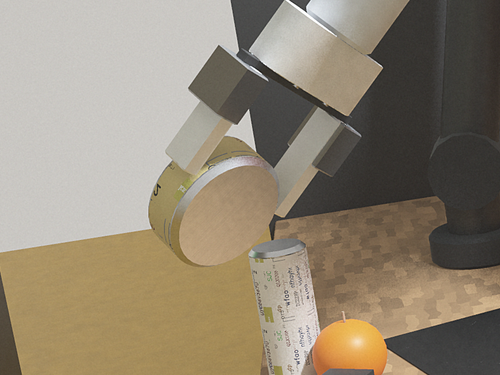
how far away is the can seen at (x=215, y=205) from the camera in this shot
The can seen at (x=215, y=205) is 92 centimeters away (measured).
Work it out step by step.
Distance from the camera ≈ 92.0 cm (given)
Answer: 92.0 cm
